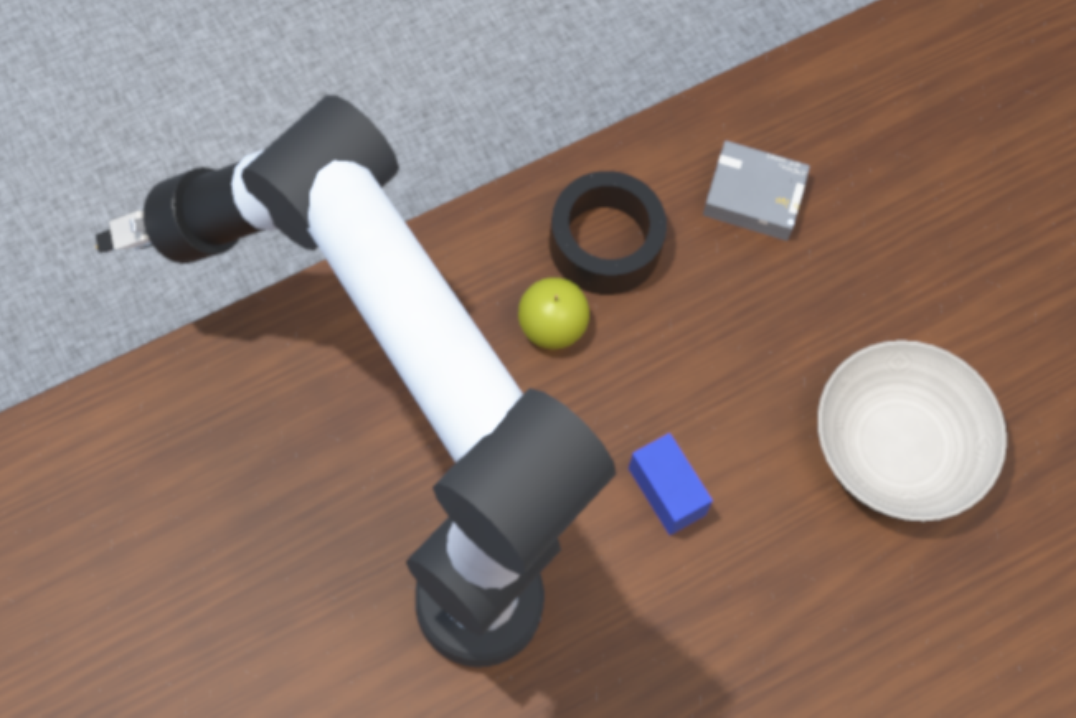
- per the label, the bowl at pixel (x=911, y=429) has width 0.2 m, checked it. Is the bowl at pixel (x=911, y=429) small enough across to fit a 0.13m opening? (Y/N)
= N
